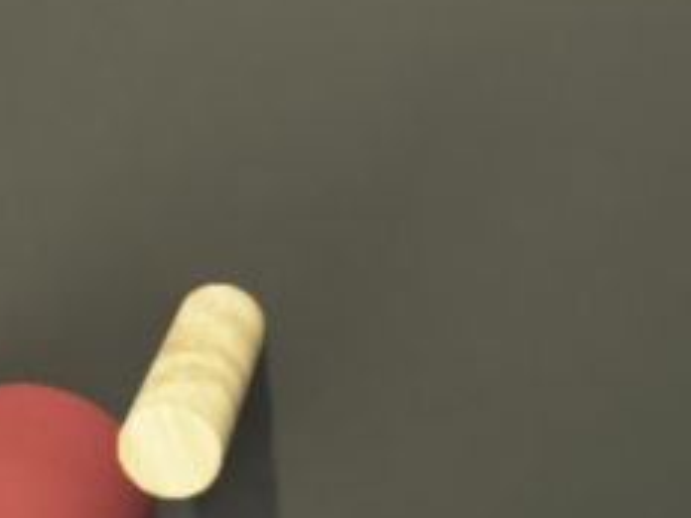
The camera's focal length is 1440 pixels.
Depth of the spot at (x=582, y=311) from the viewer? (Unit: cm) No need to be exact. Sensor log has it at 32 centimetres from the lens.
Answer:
32 centimetres
